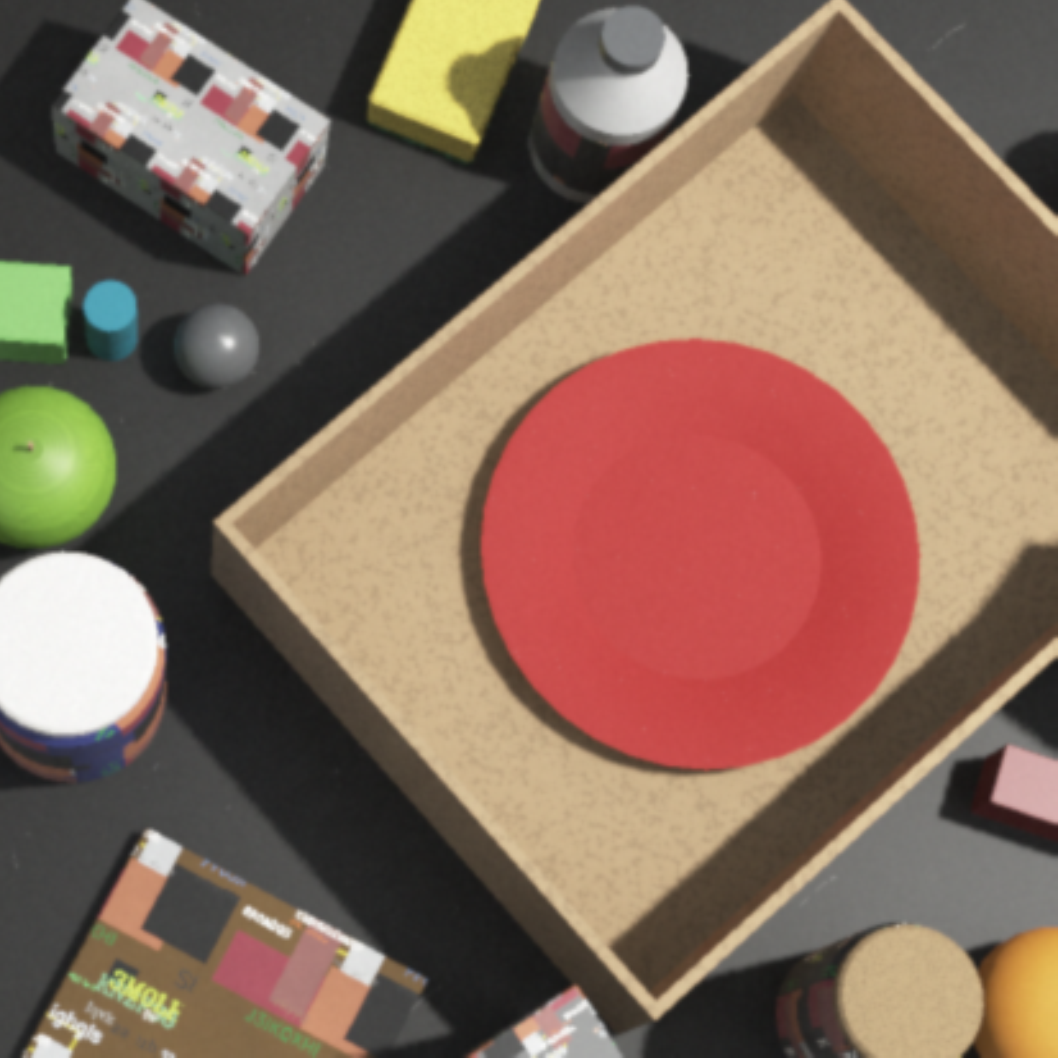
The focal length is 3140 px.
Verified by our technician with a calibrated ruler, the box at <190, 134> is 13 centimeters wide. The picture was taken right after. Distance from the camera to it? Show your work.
Actual size = 13.0 cm, as given
Edge pixels: (82, 63), (296, 203)
Size in the image = sqrt((296 - 82)^2 + (203 - 63)^2) = 256 px
Depth = focal length * actual size / size in the image = 3140 * 13.0 / 256 = 159.5 cm
